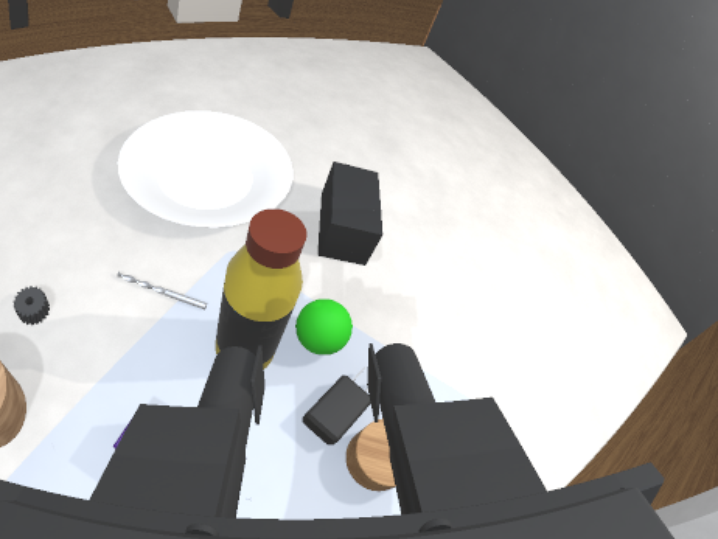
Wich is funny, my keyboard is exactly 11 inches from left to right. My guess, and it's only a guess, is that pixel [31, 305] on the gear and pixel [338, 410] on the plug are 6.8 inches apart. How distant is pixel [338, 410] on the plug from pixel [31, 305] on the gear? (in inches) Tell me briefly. That's roughly 9.3 inches.
